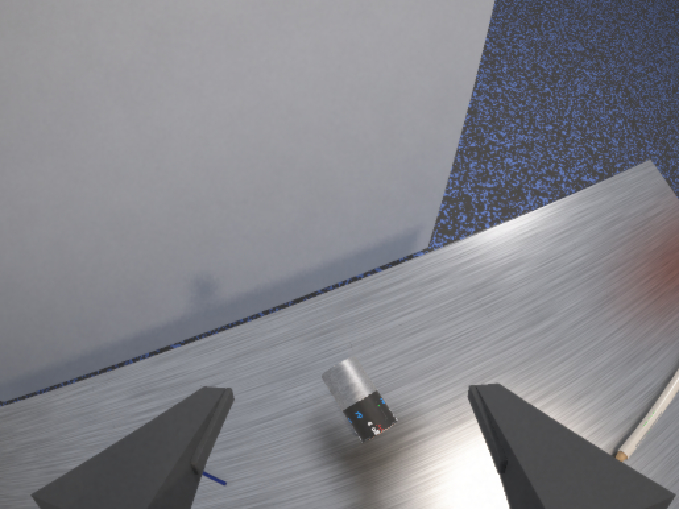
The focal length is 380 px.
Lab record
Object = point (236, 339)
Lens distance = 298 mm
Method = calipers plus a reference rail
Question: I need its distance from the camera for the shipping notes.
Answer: 298 mm

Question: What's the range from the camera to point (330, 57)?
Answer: 527 mm

